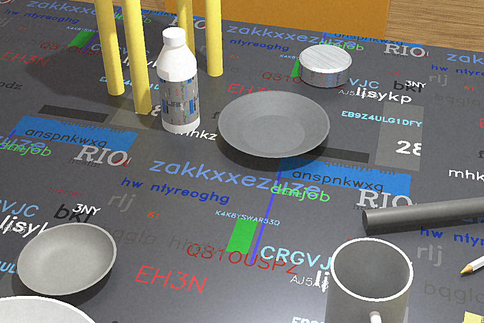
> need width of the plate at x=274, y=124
15.9 centimetres
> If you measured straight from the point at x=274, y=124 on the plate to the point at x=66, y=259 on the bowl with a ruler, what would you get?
35.7 centimetres
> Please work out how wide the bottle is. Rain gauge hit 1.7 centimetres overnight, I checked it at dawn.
5.3 centimetres
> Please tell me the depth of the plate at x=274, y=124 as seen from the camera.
99.9 centimetres
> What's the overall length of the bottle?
15.6 centimetres
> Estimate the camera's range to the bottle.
92.9 centimetres
